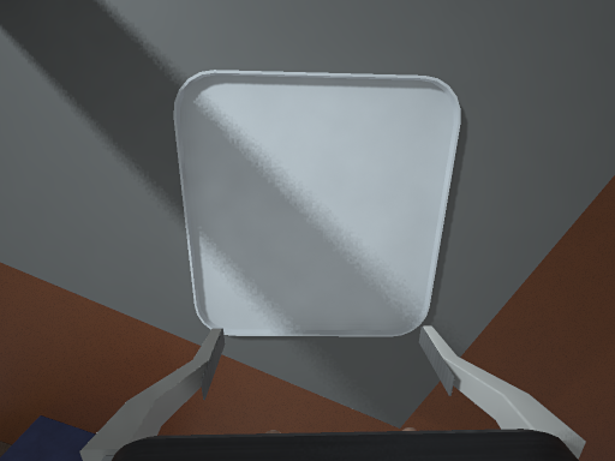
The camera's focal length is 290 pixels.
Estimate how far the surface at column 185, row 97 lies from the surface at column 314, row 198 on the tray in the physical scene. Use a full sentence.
The vector from the surface at column 314, row 198 on the tray to the surface at column 185, row 97 has a length of 14.2 cm.
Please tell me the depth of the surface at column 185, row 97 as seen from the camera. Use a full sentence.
The distance between the lens and the surface at column 185, row 97 is 24.8 cm.
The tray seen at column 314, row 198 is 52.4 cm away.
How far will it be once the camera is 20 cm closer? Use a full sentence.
Going by the figure you gave, it's 32.4 cm.
